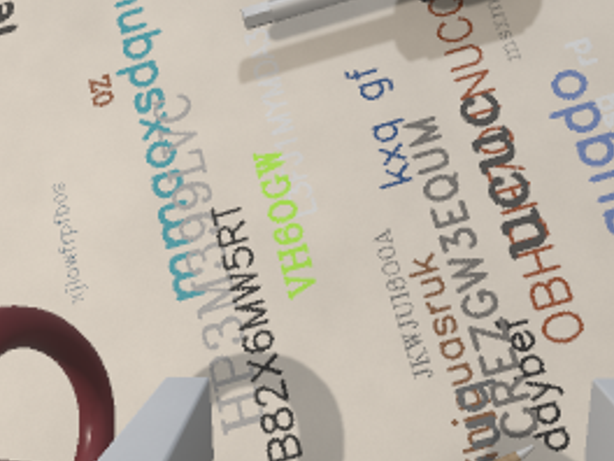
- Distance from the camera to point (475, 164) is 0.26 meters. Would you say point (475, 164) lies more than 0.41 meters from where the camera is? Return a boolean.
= false
